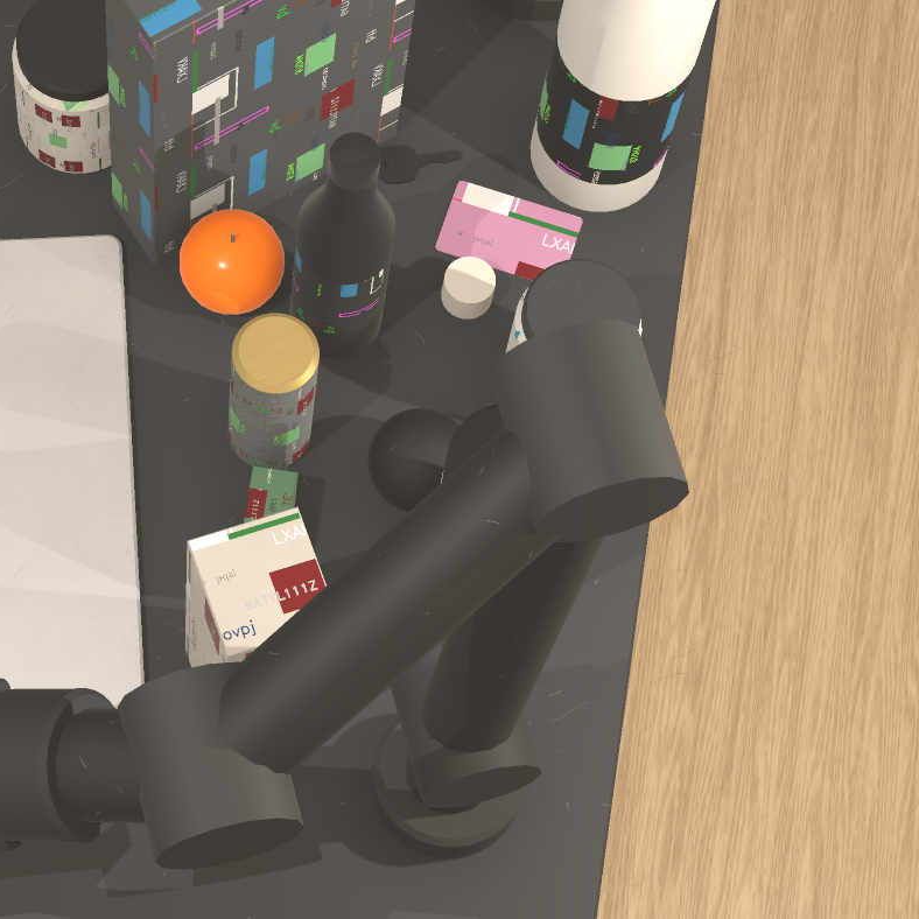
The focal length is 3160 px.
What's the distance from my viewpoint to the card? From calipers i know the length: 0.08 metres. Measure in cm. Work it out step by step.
Real span = 8.0 cm (your figure)
Opposite edges: (447, 214), (571, 253)
Span in the image = √((571 - 447)² + (253 - 214)²) = 130 px
Distance = focal length × real span / span in the image = 3160 × 8.0 / 130 = 194.5 cm
